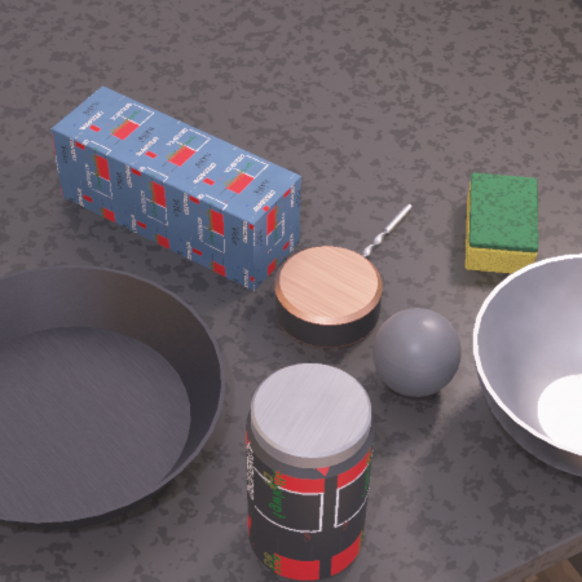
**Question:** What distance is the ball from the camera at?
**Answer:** It's 94.1 centimetres away.

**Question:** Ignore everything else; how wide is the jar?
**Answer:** roughly 7.7 centimetres

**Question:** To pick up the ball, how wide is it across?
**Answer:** Just about 6.5 centimetres.

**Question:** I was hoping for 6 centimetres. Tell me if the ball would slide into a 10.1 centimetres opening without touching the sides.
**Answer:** yep

